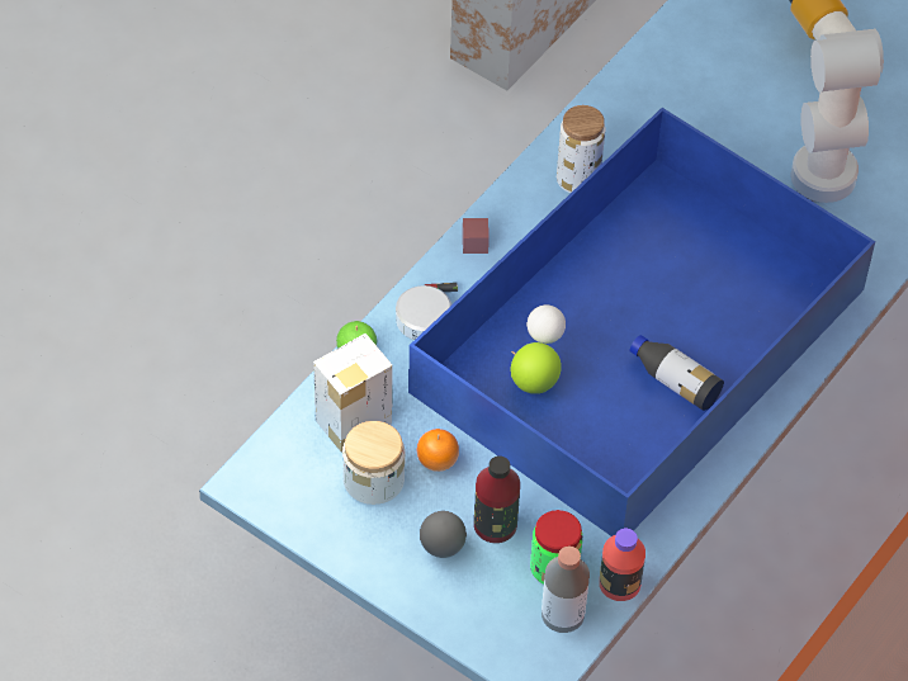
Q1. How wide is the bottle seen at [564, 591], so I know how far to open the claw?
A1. 0.06 metres

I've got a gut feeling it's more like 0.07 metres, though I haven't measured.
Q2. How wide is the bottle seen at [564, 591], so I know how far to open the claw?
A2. 0.06 metres

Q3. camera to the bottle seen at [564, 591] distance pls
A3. 3.75 metres

